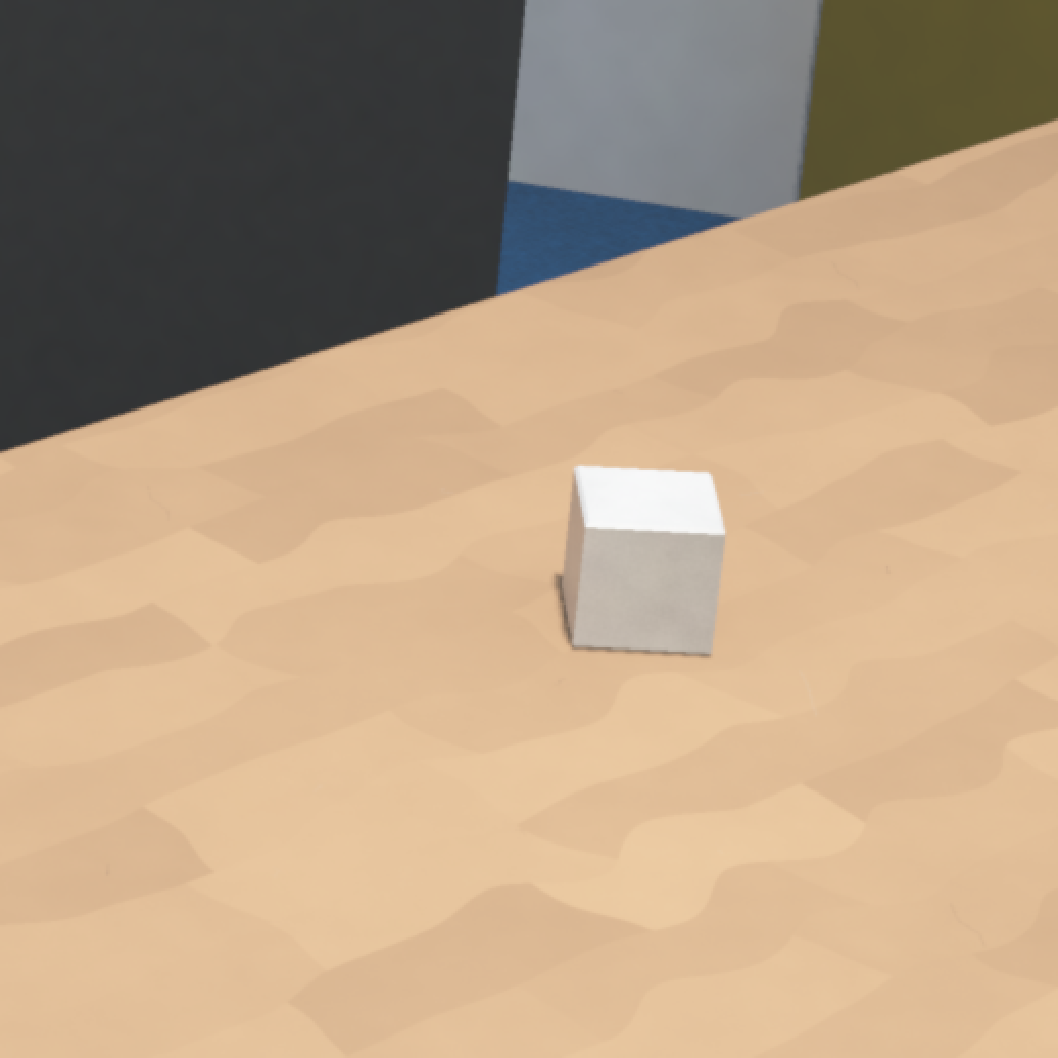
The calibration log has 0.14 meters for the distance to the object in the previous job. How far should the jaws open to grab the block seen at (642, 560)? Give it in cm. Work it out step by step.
Distance ≈ 168.6 cm
Edge pixels: (563, 556), (722, 564)
Span in pixels = √((722 - 563)² + (564 - 556)²) = 159 px
Focal length ≈ 5630 px
Real span = distance · span in pixels / focal length = 168.6 · 159 / 5630 = 4.8 cm
